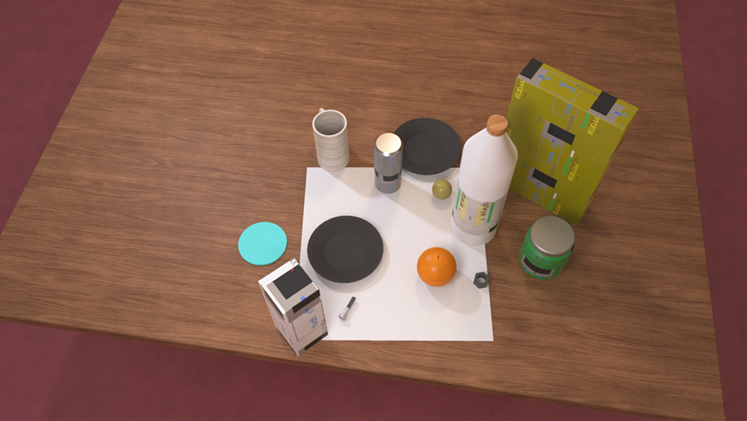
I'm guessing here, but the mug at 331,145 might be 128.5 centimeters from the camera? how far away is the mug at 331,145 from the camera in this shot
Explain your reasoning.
Physical span ≈ 6.2 cm
Edge pixels: (314, 140), (347, 138)
Apparent span = √((347 - 314)² + (140 - 138)²) = 33 px
Focal length ≈ 650 px
Depth = focal length · physical span / apparent span = 650 · 6.2 / 33 = 122.1 cm
